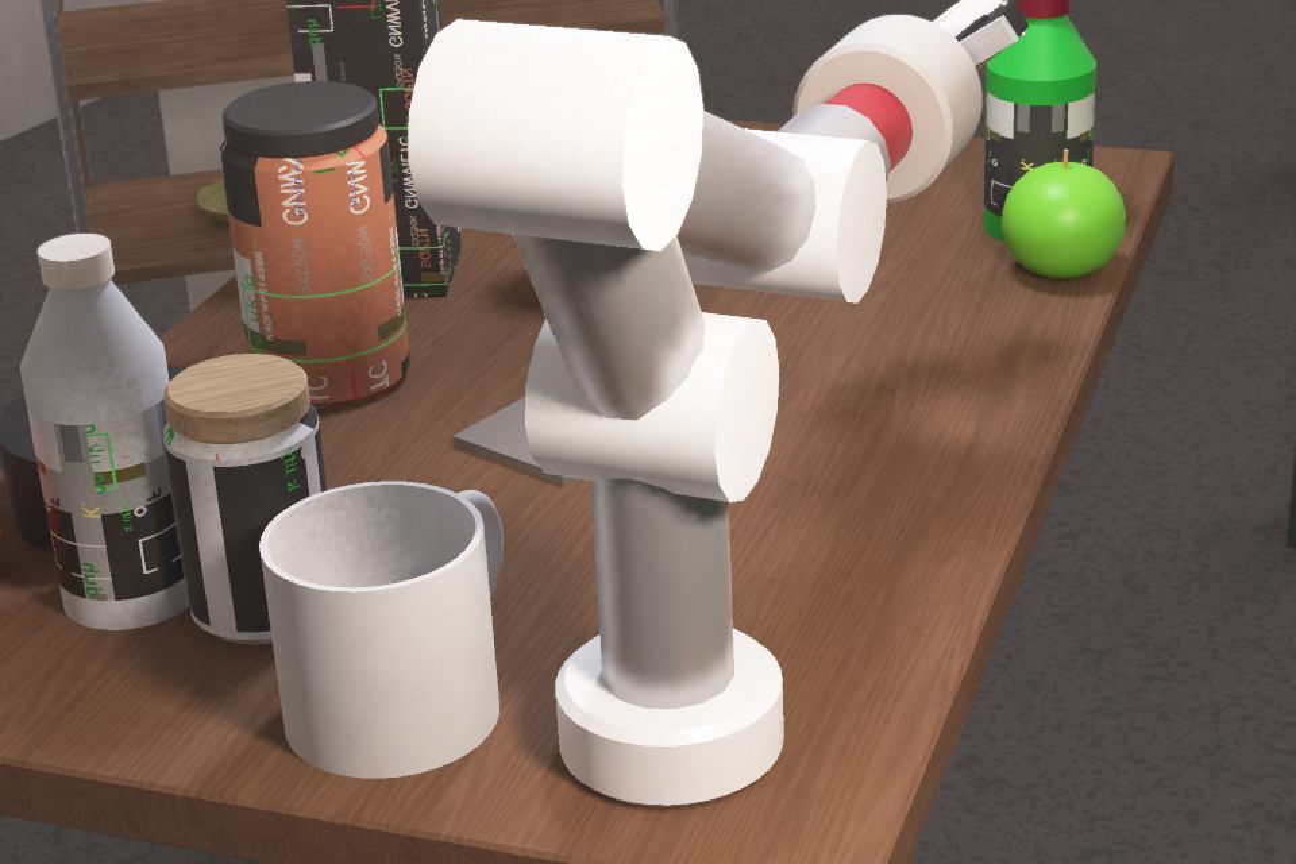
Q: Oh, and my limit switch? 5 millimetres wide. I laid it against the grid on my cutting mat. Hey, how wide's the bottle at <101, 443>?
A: 57 millimetres
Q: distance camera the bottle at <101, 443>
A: 1011 millimetres
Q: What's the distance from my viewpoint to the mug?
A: 916 millimetres
